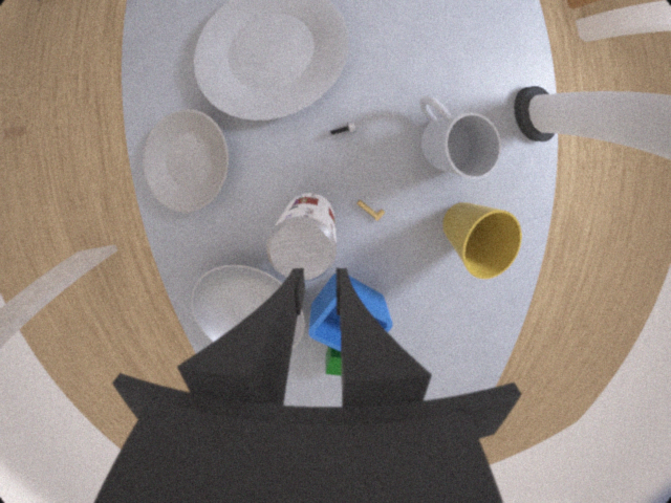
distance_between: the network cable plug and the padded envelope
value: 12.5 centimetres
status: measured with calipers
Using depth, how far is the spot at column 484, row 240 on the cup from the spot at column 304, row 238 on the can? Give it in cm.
Looks like 26.5 centimetres.

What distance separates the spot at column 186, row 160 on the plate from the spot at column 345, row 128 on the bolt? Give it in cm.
Estimated: 22.2 centimetres.

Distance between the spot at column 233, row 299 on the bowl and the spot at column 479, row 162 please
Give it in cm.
They're about 41.3 centimetres apart.

